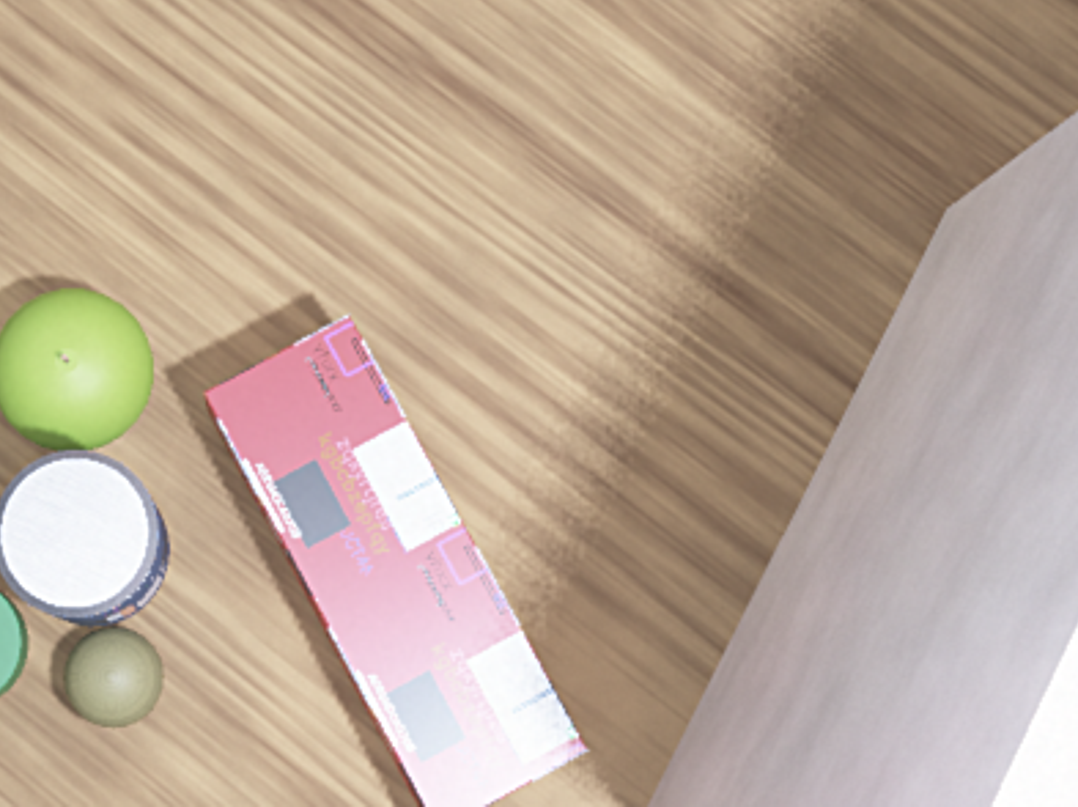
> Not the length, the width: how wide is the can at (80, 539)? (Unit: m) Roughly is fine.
0.07 metres
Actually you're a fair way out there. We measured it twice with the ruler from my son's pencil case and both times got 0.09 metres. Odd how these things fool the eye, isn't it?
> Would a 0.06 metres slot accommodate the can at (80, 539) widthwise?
nope
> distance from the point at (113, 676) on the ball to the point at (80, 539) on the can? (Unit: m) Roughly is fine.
0.12 metres
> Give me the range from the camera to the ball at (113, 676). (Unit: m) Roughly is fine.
1.39 metres
